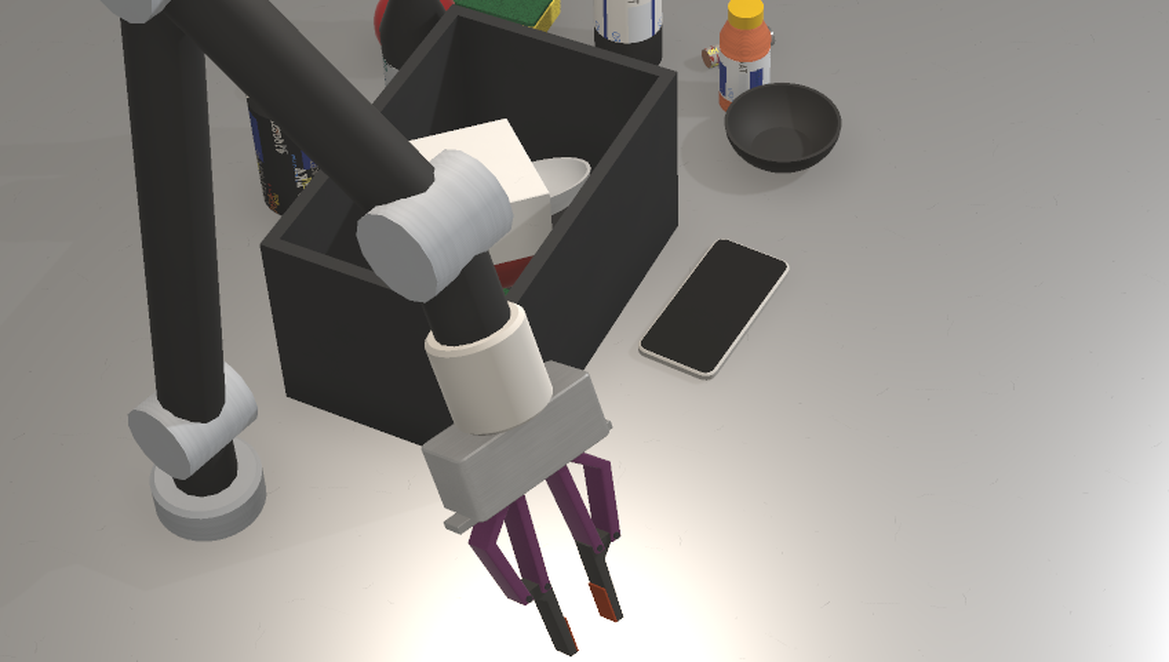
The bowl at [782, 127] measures 0.1 metres across.
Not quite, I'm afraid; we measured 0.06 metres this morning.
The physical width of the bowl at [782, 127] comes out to 0.06 metres.
